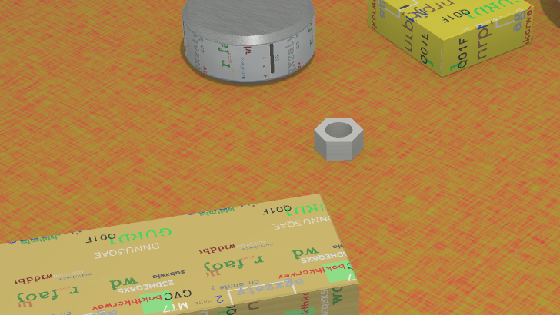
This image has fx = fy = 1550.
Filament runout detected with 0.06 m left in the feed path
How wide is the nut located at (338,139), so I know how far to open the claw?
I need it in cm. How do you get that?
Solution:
Depth ≈ 92.0 cm
Endpoints: (314, 139), (363, 139)
Size in the image = 363 − 314 = 49 px
Physical size = depth × size in the image / focal length = 92.0 × 49 / 1550 = 2.9 cm
